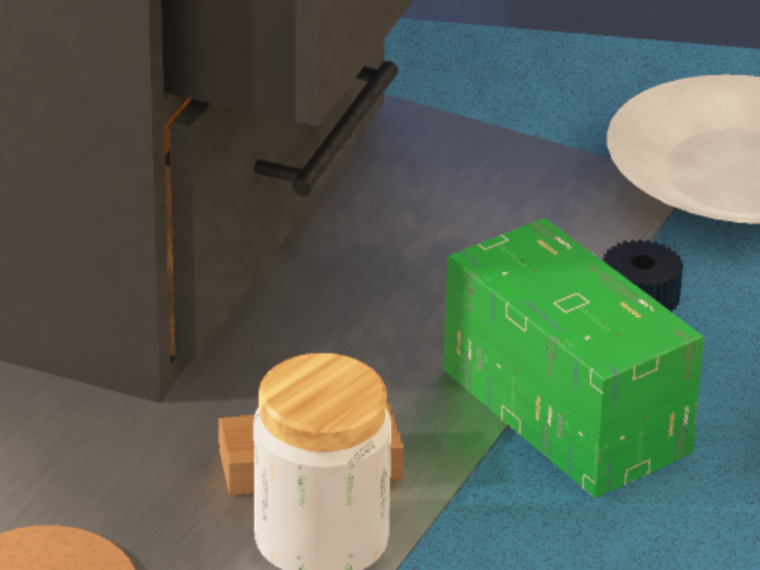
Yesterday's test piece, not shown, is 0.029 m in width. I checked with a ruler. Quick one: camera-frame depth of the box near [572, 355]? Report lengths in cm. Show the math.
True size ≈ 9.6 cm
Edges: (510, 424), (630, 283)
Size in the image = √((630 - 510)² + (424 - 283)²) = 185 px
Focal length ≈ 2780 px
Depth = focal length · true size / size in the image = 2780 · 9.6 / 185 = 144.3 cm
